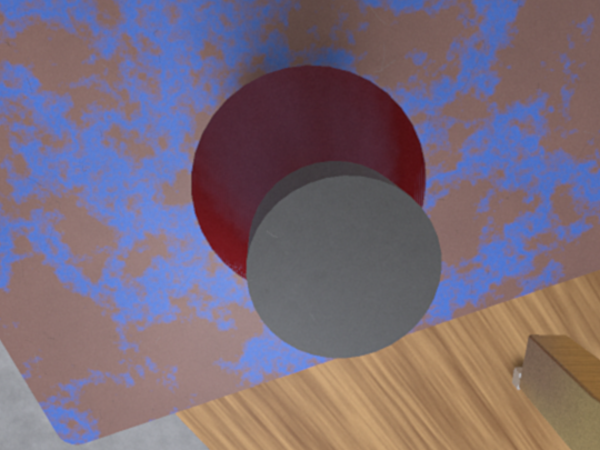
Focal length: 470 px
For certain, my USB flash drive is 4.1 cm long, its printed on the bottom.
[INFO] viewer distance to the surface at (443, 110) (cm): 25.7
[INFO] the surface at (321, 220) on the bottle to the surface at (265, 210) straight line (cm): 0.9
